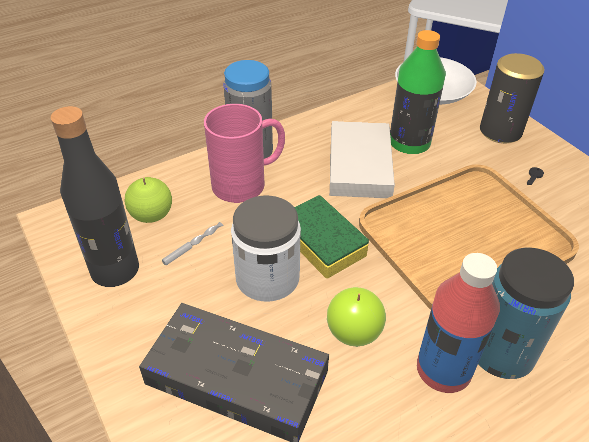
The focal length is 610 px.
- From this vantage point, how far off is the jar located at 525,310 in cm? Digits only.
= 56.6
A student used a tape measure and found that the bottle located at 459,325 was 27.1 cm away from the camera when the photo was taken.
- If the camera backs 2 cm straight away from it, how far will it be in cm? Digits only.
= 29.1
